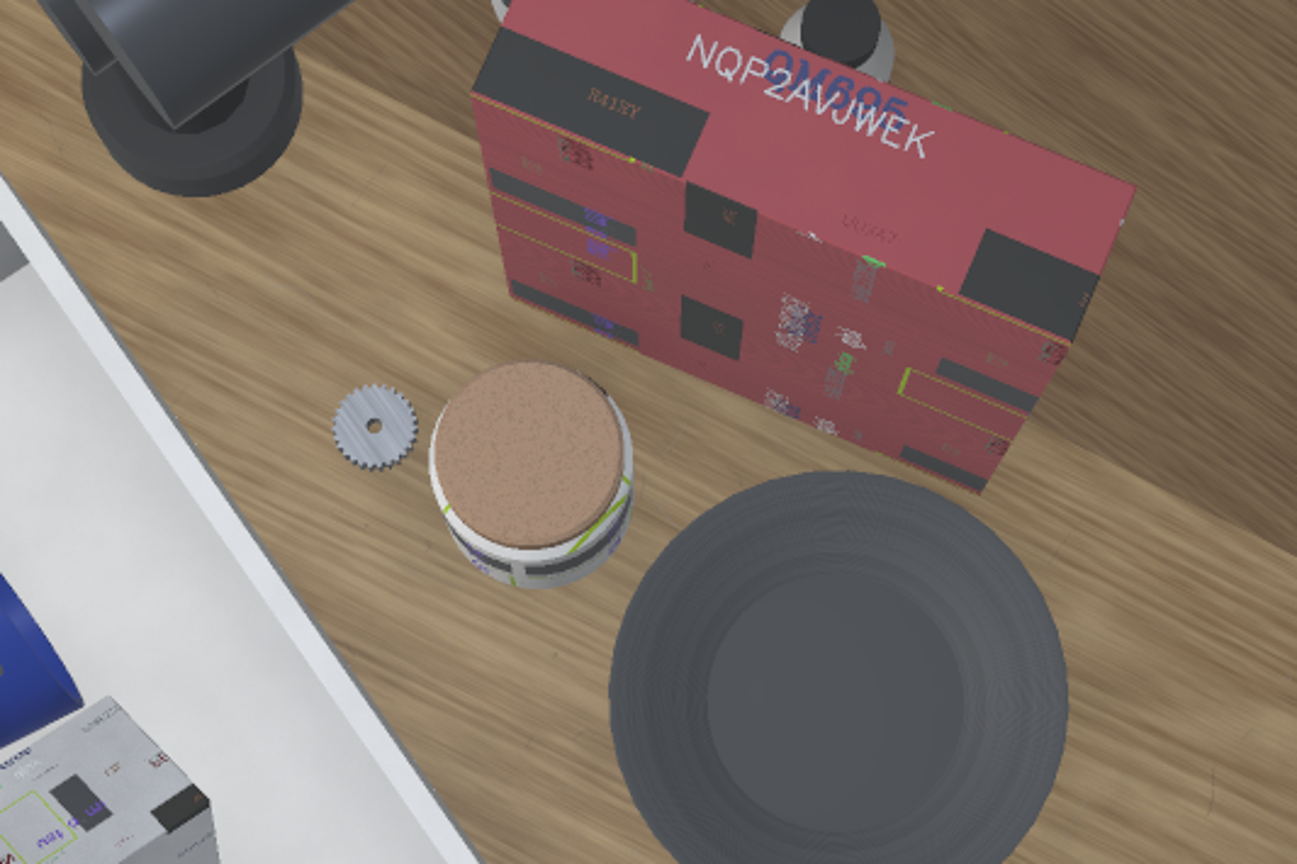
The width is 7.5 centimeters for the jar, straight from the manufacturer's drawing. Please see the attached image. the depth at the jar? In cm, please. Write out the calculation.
True size = 7.5 cm (as stated)
Endpoints: (439, 505), (628, 442)
Size in the image = sqrt((628 - 439)^2 + (505 - 442)^2) = 199 px
Focal length: about 3240 px
Depth = focal length * true size / size in the image = 3240 * 7.5 / 199 = 122.1 cm
